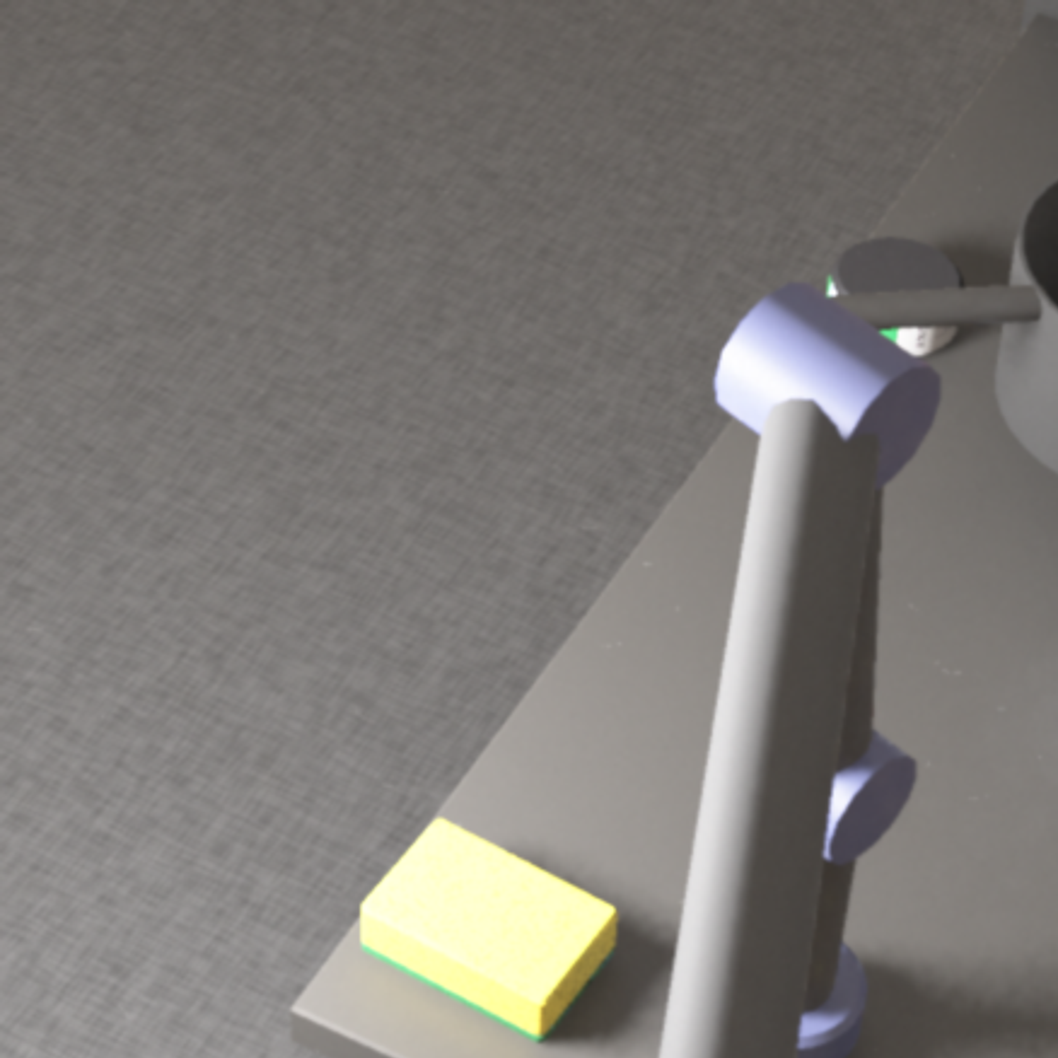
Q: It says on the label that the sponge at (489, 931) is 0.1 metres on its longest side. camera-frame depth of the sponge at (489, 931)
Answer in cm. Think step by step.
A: Real span ≈ 10.0 cm, as given
Opposite edges: (389, 876), (587, 982)
Span in the image = √((587 − 389)² + (982 − 876)²) = 225 px
Focal length ≈ 3040 px
Distance from the camera = focal length × real span / span in the image = 3040 × 10.0 / 225 = 135.1 cm
